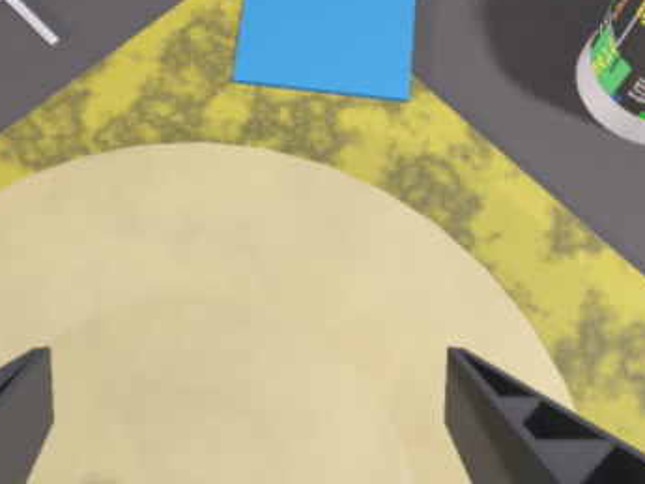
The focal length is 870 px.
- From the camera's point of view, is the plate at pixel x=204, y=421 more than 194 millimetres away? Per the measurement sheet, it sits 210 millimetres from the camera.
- Yes
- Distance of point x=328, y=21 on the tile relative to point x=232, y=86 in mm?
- 35 millimetres
